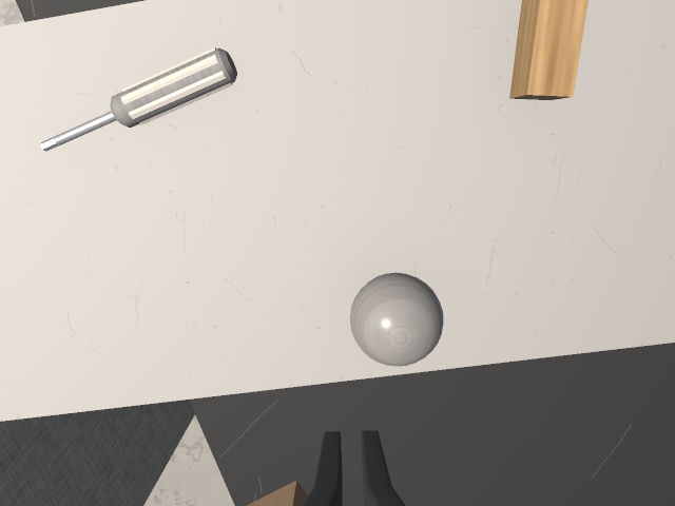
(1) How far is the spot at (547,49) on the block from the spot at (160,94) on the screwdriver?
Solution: 21.3 cm
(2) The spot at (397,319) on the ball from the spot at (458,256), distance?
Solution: 7.4 cm
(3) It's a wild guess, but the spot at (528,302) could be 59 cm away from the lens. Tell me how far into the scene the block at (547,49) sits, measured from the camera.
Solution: 25 cm
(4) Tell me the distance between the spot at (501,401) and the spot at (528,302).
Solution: 7.5 cm
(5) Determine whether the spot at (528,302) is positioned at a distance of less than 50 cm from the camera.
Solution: yes
